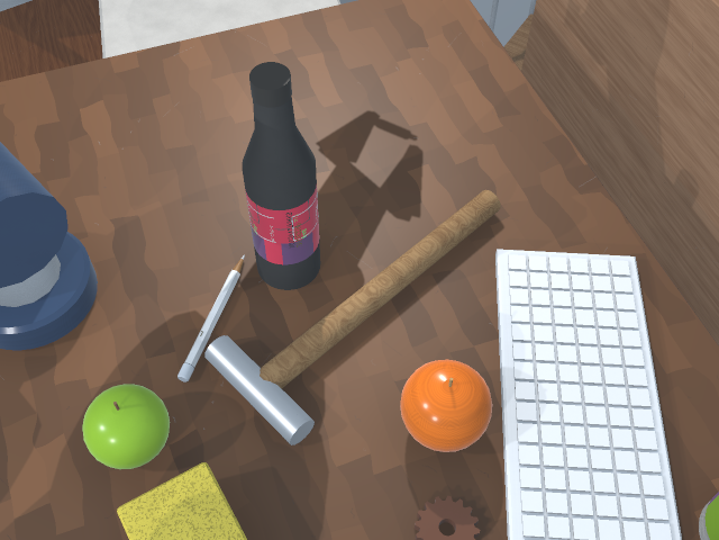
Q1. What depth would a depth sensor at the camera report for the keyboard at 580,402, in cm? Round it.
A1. about 69 centimeters

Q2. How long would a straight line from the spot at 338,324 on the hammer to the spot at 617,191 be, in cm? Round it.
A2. about 53 centimeters

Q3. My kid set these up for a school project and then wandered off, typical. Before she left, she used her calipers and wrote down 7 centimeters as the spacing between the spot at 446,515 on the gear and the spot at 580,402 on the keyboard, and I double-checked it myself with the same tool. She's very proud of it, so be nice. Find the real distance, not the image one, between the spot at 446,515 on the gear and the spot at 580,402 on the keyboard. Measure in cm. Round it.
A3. 7 centimeters

